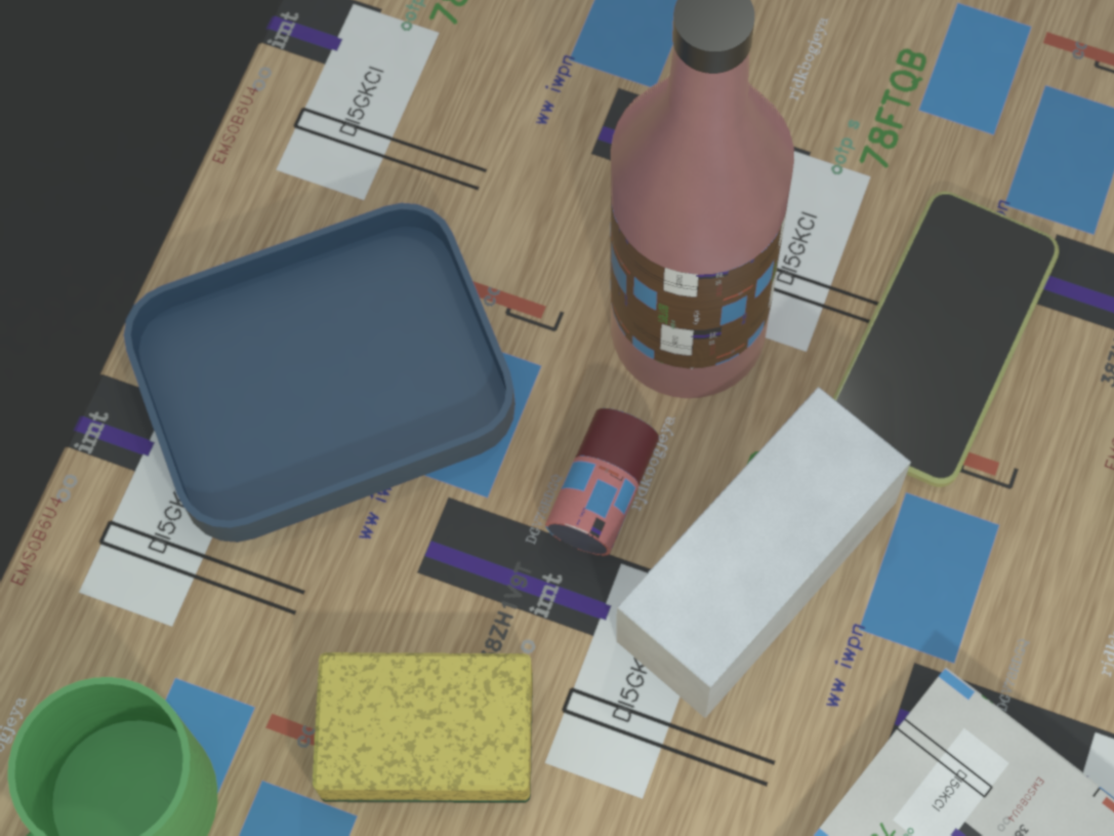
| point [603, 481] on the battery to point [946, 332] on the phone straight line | 0.19 m |
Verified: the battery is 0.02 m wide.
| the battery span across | 0.02 m |
